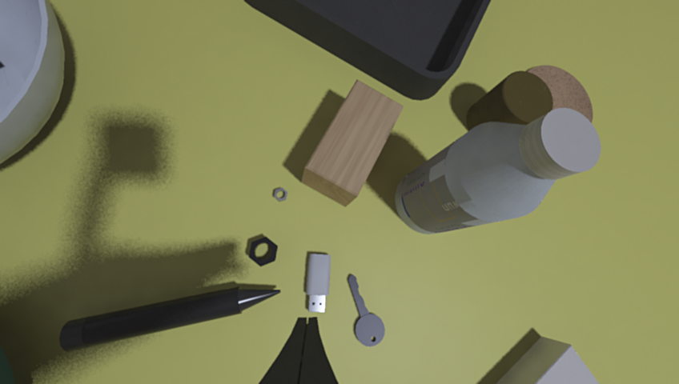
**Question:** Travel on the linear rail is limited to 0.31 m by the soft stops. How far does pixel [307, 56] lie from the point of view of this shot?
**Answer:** ~0.281 m

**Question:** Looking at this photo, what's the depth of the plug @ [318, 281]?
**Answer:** ~0.23 m

